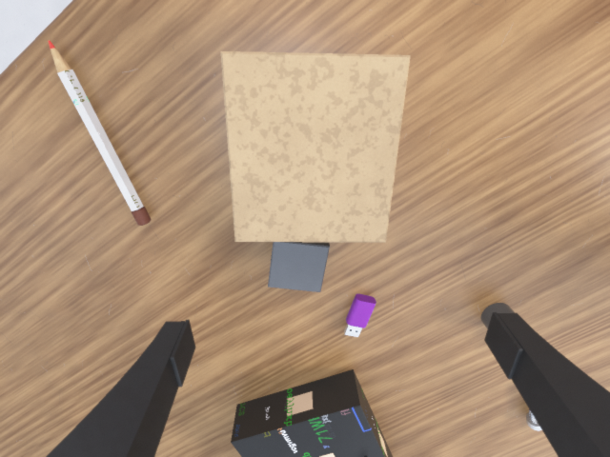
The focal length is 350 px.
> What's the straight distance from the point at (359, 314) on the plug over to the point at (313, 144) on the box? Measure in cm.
About 17 cm.
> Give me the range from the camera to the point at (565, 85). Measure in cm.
About 21.5 cm.
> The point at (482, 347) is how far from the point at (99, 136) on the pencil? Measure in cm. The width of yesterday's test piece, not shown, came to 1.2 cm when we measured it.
About 33.8 cm.
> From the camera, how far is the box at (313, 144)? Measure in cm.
About 14.6 cm.
